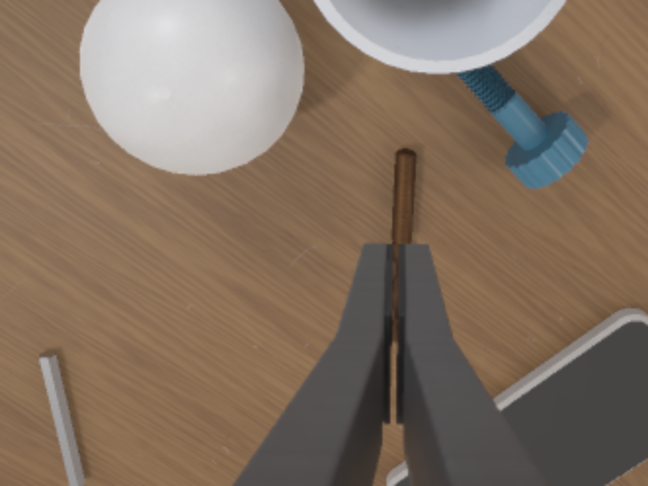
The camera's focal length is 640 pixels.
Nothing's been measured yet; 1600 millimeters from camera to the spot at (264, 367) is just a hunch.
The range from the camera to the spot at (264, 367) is 292 millimeters.
